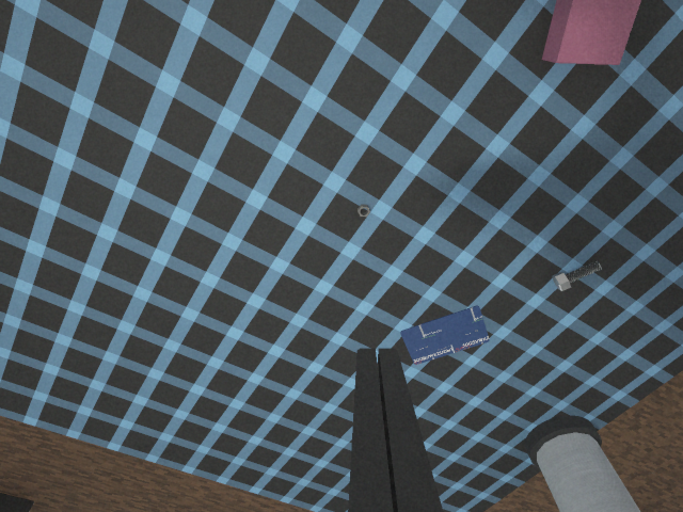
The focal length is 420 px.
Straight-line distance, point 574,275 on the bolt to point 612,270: 4.5 cm.
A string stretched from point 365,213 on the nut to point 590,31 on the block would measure 20.6 cm.
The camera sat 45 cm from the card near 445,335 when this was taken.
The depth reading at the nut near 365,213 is 37.1 cm.
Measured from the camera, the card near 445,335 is 45 cm away.
